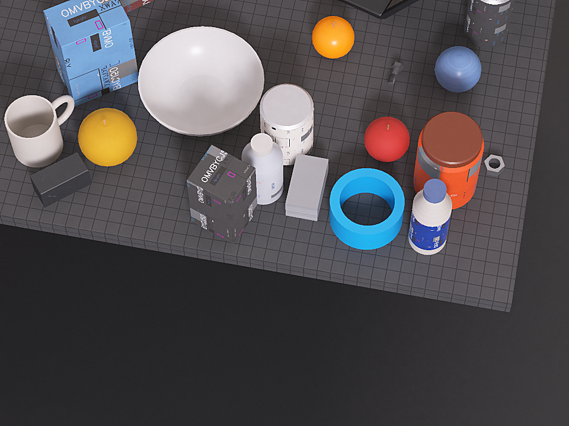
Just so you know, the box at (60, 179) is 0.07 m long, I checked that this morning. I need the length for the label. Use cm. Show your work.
True size = 7.0 cm (given)
Answer: 7.0 cm
